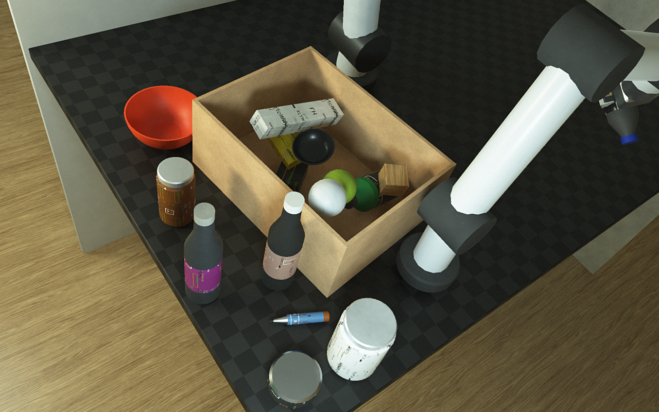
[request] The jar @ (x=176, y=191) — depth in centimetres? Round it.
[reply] The jar @ (x=176, y=191) sits 96 cm from the camera.
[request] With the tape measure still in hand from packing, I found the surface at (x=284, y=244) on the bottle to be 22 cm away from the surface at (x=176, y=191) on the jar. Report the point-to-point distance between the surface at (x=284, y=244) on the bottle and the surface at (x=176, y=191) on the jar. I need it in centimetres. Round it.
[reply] The distance from the surface at (x=284, y=244) on the bottle to the surface at (x=176, y=191) on the jar is 22 cm.
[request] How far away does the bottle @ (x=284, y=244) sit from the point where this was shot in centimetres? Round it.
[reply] Seen from the camera, the bottle @ (x=284, y=244) lies at a depth of 90 cm.
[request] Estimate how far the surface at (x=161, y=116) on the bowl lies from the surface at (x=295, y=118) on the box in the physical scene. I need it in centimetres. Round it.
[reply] From the surface at (x=295, y=118) on the box to the surface at (x=161, y=116) on the bowl it is 32 cm.
